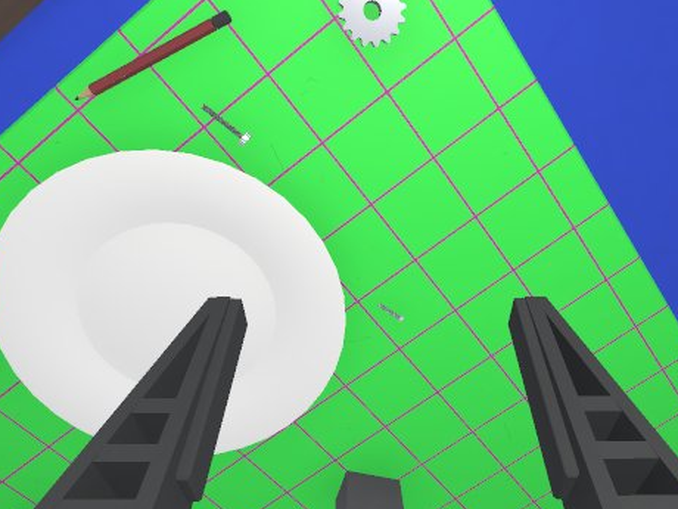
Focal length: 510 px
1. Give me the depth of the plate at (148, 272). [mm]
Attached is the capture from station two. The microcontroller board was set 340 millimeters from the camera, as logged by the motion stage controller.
364mm
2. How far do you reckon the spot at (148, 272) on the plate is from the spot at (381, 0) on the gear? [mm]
232mm
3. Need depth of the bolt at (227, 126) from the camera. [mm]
326mm
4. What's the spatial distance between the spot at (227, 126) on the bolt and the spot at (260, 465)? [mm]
276mm
